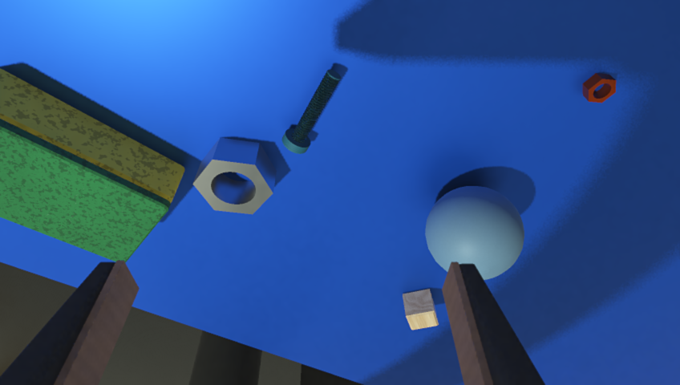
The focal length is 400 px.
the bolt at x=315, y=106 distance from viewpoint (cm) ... 20.1
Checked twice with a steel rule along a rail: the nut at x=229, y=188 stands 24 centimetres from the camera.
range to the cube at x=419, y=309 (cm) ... 32
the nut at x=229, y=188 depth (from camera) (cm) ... 24
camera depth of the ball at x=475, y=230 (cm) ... 21.5
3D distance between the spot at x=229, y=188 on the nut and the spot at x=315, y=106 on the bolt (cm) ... 7.9
